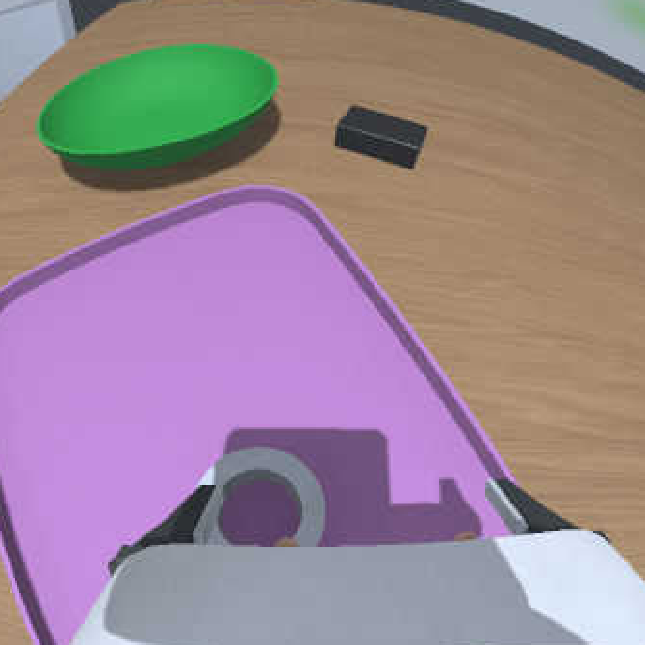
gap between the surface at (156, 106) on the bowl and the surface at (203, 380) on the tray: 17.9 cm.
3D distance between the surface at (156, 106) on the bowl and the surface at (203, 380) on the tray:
17.9 cm
